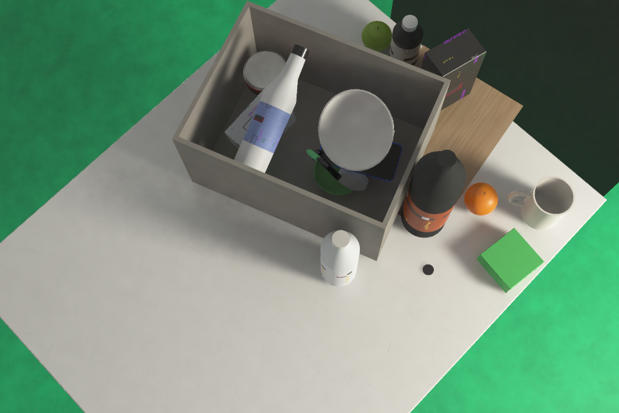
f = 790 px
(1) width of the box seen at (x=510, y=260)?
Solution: Around 9 cm across.
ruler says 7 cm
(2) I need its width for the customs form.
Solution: No need to estimate: it's 7 cm.
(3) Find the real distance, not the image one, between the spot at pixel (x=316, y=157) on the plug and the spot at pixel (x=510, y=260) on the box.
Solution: It comes to 31 cm.
